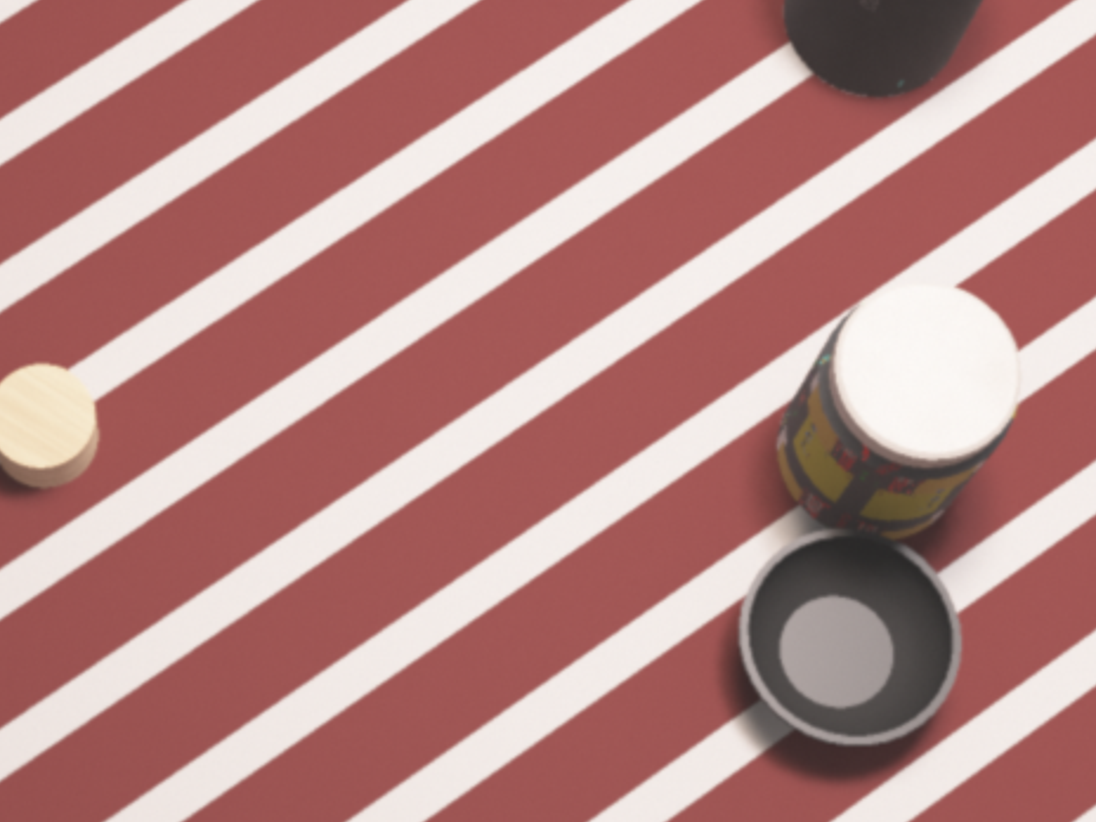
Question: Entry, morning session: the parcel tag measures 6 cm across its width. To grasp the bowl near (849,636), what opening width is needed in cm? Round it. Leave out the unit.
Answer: 8

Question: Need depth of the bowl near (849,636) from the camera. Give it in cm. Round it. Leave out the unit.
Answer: 122

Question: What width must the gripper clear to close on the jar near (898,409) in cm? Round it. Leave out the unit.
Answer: 7

